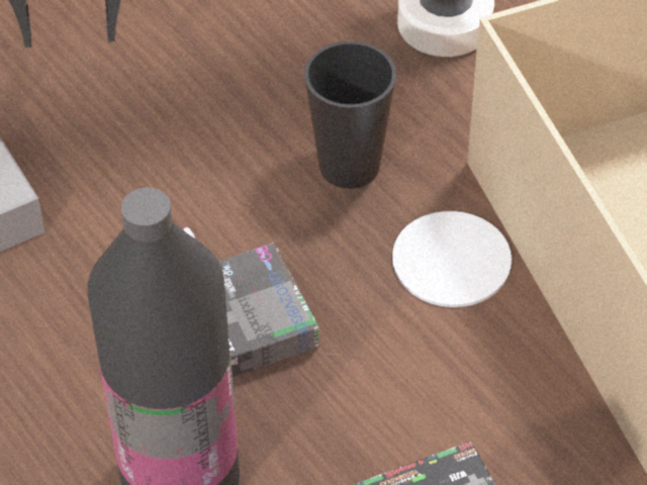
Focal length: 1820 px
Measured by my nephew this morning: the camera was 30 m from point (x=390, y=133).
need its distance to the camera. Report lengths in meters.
That 30 m doesn't fit this picture. I'd estimate 1.561 m.
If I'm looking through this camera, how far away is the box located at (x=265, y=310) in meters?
1.41 m
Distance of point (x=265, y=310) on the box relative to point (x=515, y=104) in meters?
0.249 m
